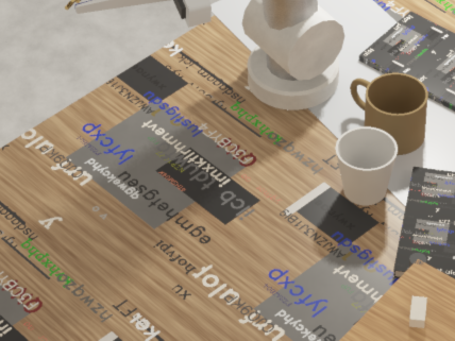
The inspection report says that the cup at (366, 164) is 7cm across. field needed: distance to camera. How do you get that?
True span = 7.0 cm (given)
Edge pixels: (339, 165), (392, 165)
Apparent span = 392 − 339 = 53 px
Focal length ≈ 1940 px
Distance = focal length × true span / apparent span = 1940 × 7.0 / 53 = 256.2 cm
